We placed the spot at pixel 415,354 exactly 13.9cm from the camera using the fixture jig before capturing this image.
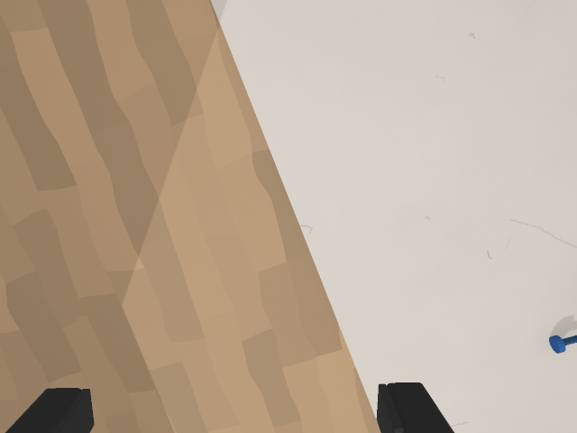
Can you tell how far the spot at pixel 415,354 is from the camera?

13.9cm

